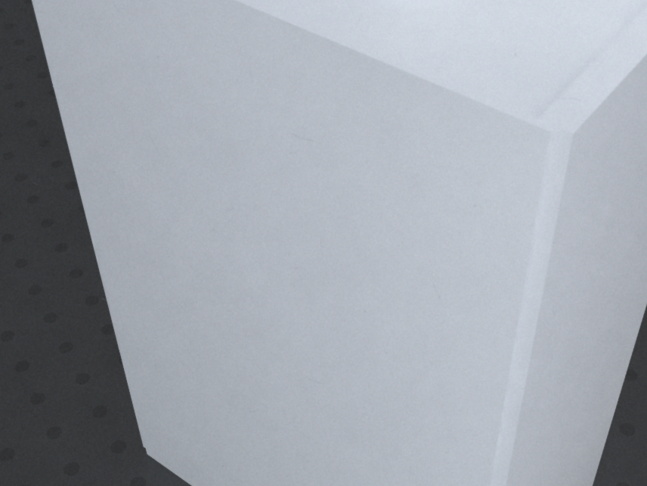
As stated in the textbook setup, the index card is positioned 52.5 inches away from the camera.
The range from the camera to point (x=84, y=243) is 43.3 inches.
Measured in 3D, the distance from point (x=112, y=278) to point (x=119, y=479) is 9.3 inches.
